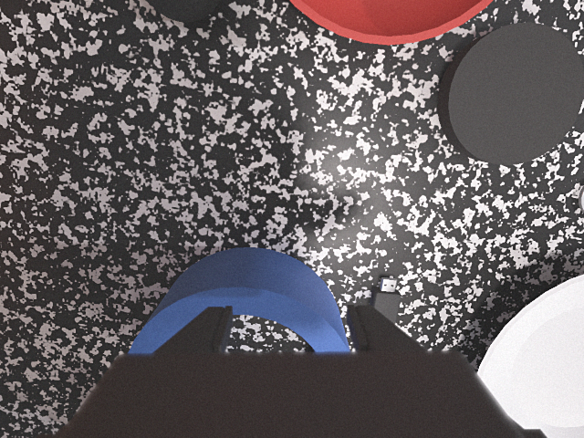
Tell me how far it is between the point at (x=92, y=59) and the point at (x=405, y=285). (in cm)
18.8cm.
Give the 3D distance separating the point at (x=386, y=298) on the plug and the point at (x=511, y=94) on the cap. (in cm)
11.1cm.
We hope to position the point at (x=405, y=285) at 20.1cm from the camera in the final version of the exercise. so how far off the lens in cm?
19.9cm.
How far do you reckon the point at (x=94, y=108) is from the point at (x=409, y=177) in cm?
15.4cm.
